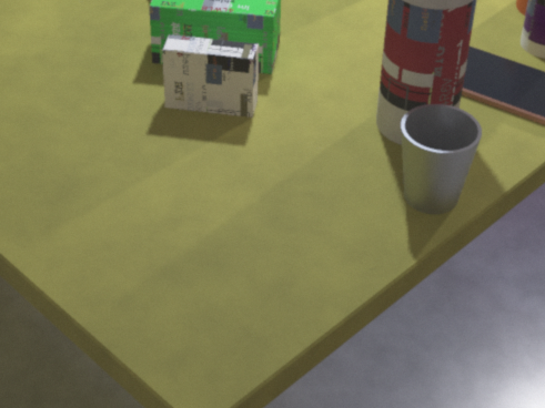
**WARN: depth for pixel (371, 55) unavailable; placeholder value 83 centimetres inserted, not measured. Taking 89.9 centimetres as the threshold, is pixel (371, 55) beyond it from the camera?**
yep

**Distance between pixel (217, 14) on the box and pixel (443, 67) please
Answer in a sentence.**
The 3D distance between pixel (217, 14) on the box and pixel (443, 67) comes to 23.8 centimetres.

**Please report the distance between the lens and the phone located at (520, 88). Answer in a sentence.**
In camera coordinates, the phone located at (520, 88) has a depth of 106.8 centimetres.

